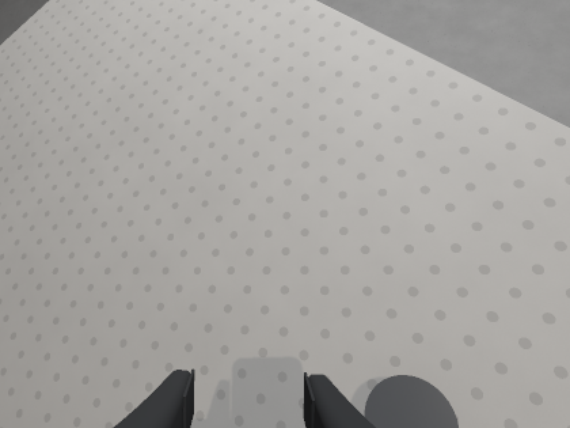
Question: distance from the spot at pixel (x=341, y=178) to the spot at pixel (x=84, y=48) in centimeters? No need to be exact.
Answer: They're about 33 cm apart.

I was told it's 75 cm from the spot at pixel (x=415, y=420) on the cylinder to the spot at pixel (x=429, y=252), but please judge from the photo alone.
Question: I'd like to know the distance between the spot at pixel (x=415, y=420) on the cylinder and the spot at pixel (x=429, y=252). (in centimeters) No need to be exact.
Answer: 10 cm or so.

